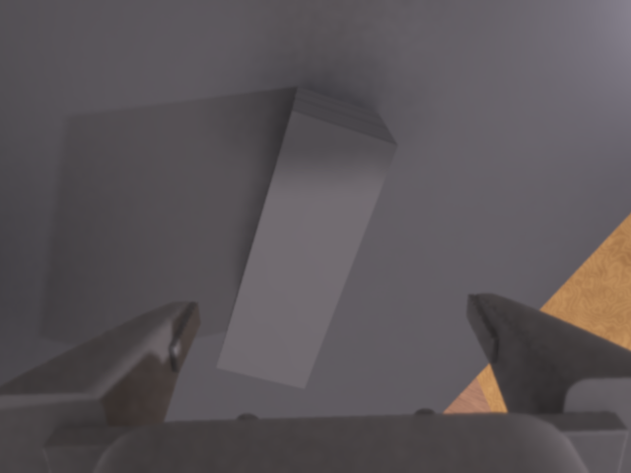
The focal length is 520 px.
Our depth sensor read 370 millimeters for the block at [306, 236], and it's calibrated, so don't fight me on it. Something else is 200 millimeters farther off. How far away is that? 570 millimeters
